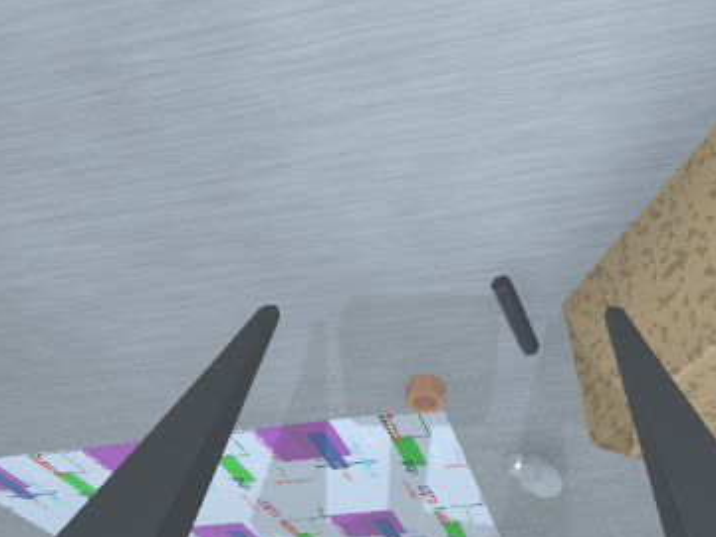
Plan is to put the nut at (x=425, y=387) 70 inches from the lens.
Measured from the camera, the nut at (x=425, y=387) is 8.2 inches away.
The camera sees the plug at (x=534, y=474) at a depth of 9.3 inches.
